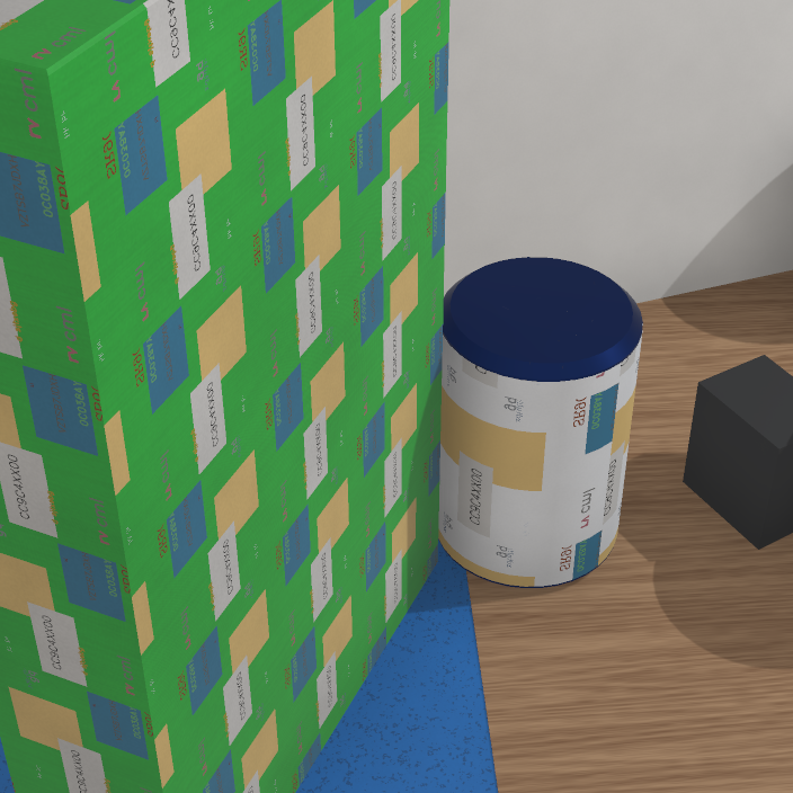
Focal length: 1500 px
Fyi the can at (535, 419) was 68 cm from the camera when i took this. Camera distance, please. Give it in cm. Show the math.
Distance ≈ 68.0 cm (from the question)
So the depth is 68.0 cm.
